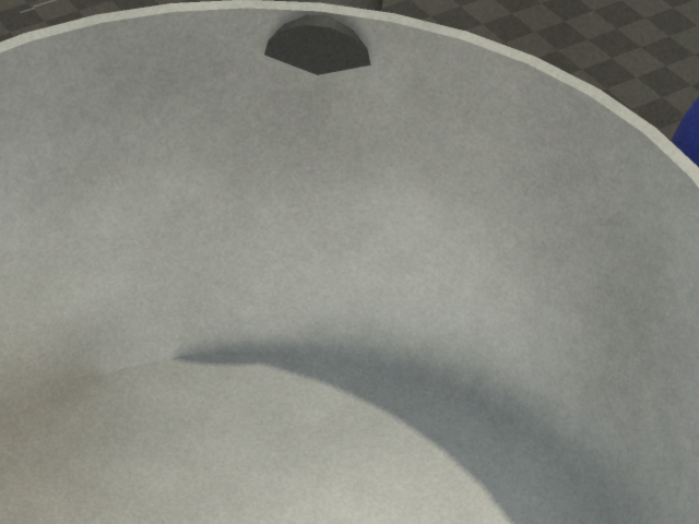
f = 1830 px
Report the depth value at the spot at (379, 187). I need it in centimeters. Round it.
38cm
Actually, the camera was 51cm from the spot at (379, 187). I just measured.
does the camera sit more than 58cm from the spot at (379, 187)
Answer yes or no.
No
